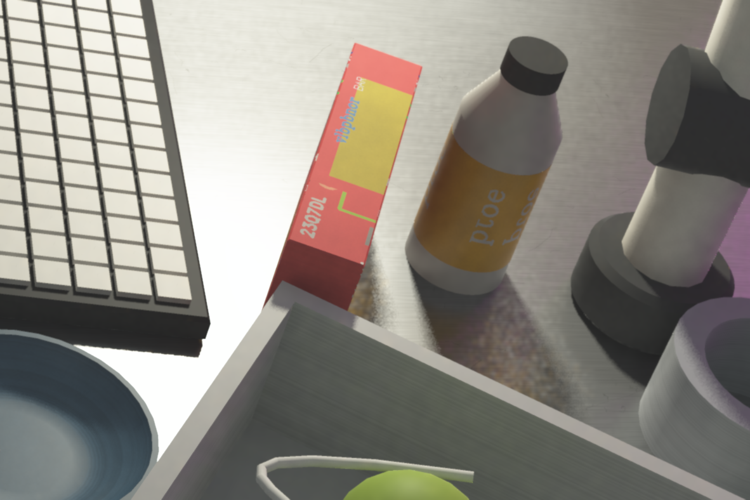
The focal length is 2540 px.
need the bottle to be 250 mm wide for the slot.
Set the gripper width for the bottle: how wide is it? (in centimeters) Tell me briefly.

About 5.2 cm.

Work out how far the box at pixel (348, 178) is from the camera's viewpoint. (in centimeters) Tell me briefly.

Roughly 115.4 cm.

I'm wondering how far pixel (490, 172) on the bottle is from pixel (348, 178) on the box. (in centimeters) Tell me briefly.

Around 9.7 cm, point to point.

